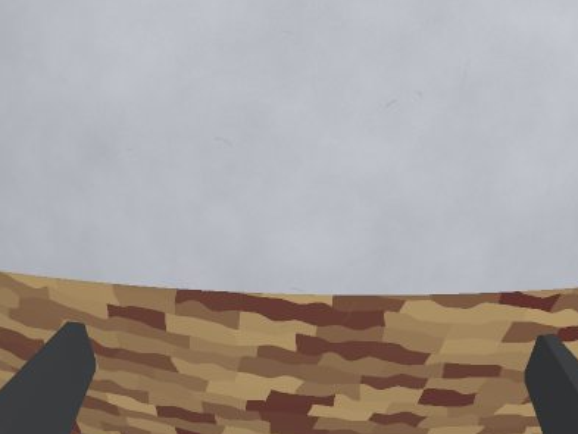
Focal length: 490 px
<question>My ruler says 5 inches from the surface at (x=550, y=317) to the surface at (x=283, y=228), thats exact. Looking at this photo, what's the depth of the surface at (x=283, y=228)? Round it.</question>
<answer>7 inches.</answer>
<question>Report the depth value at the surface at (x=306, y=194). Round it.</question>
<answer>7 inches.</answer>
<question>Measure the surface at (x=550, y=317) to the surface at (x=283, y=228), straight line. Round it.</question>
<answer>5 inches.</answer>
